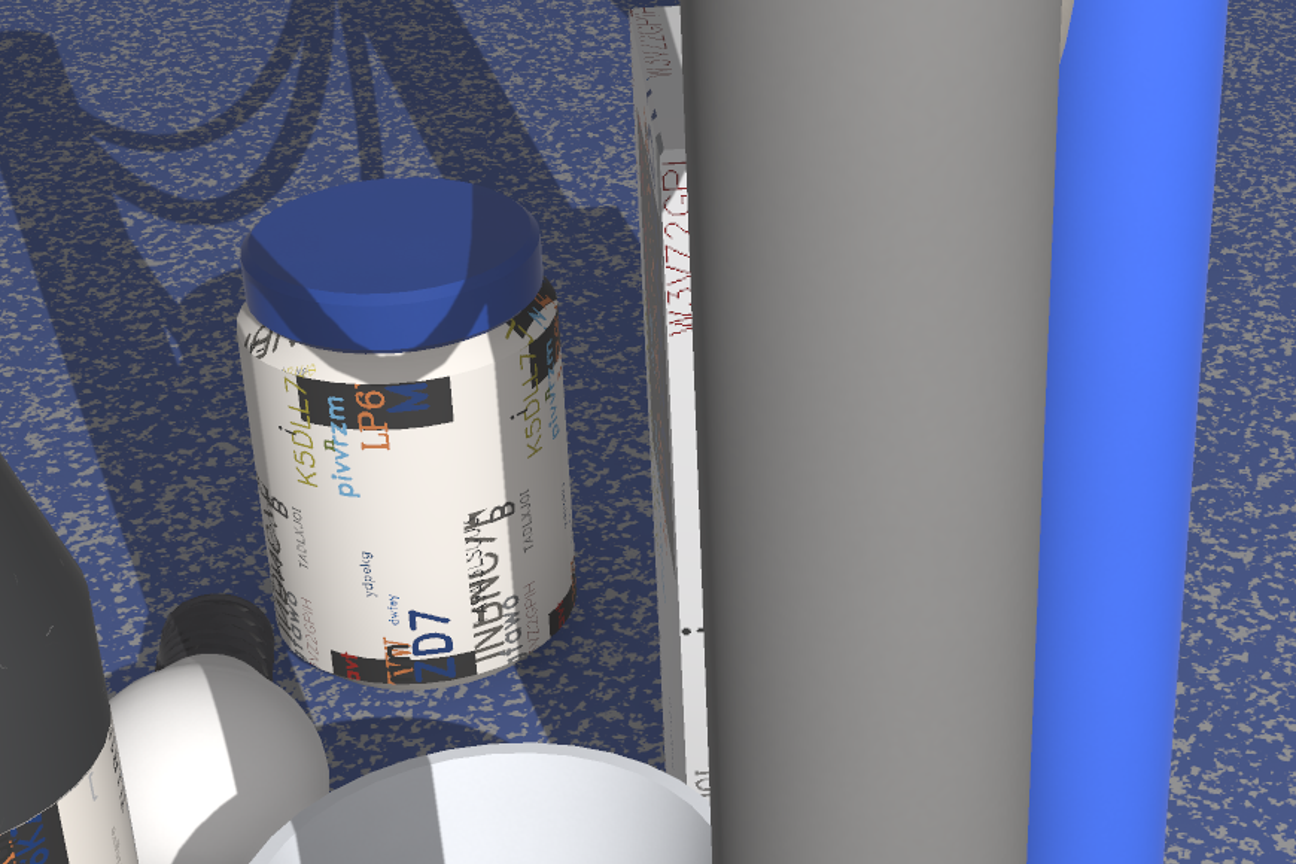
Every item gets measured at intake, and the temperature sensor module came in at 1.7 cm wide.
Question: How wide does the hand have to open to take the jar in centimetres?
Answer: 7.2 cm

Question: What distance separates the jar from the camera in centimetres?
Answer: 55.6 cm

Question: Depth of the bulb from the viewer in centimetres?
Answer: 49.7 cm

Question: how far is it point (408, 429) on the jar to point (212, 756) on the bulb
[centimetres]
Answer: 9.2 cm

